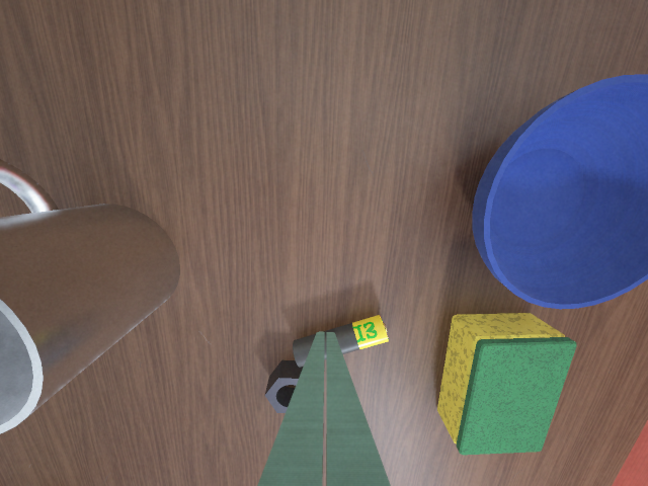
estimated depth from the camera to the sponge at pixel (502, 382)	6in
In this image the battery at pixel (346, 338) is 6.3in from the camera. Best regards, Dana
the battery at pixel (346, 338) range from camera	6.3in
